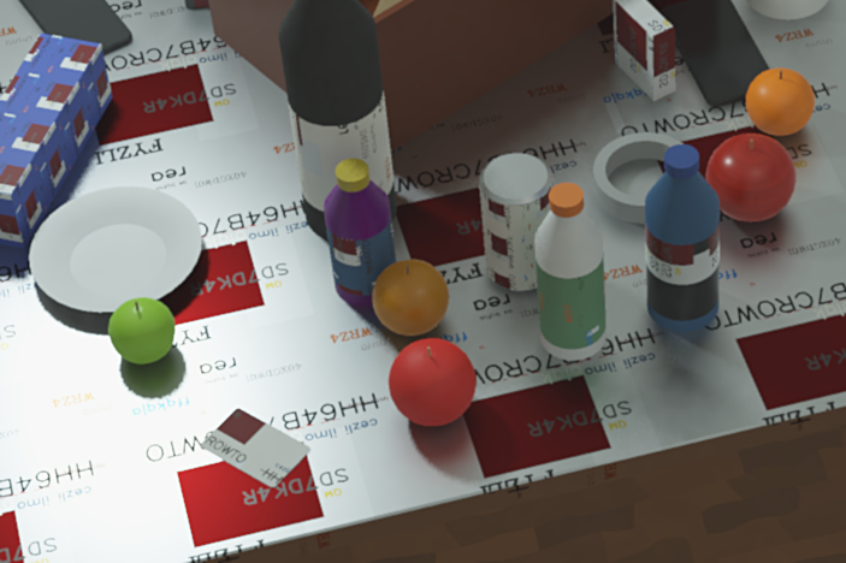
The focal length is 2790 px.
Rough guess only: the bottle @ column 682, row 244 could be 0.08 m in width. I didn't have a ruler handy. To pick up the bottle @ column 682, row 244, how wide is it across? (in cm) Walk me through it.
Distance from the camera ~ 246.9 cm
Edge pixels: (645, 238), (719, 238)
Apparent span = 719 - 645 = 74 px
Real span = distance from the camera * apparent span / focal length = 246.9 * 74 / 2790 = 6.5 cm
